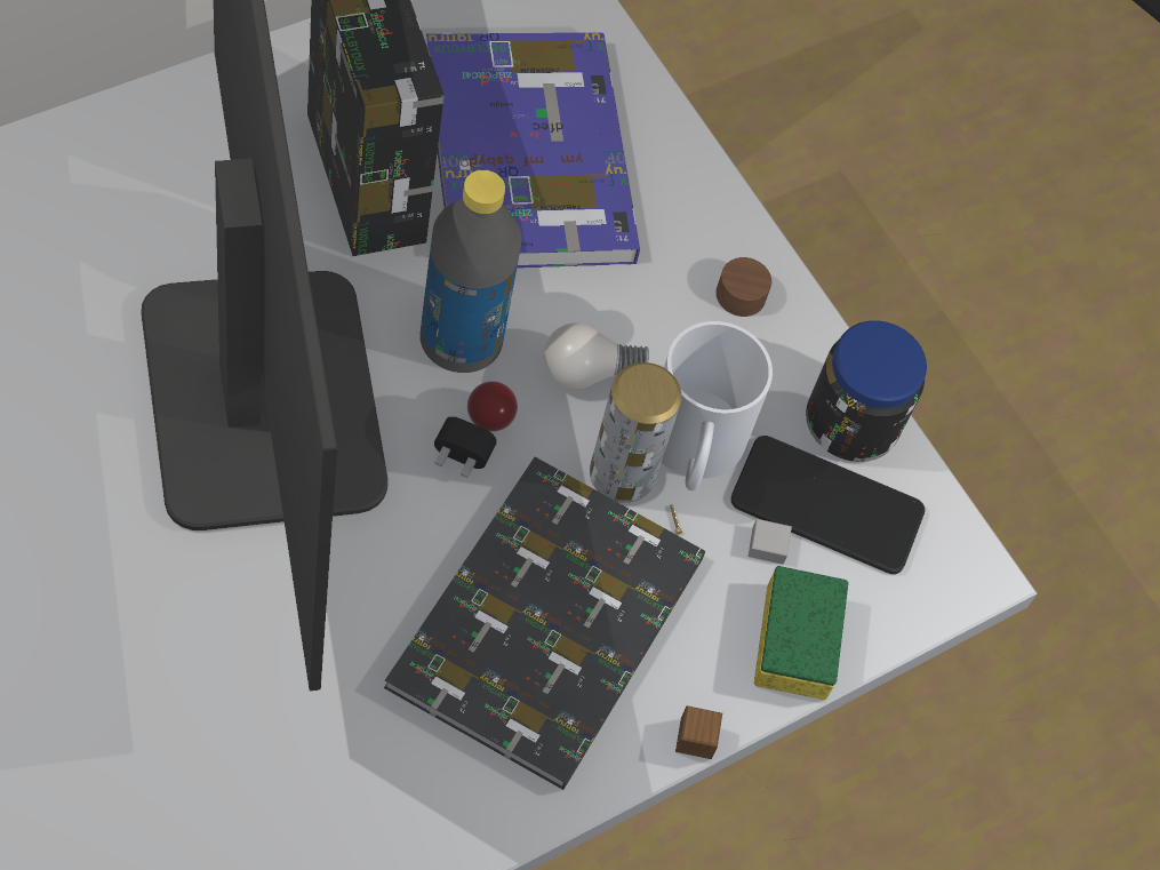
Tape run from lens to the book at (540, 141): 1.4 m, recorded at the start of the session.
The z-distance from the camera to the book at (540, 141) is 1.4 m.
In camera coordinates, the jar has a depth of 1.3 m.
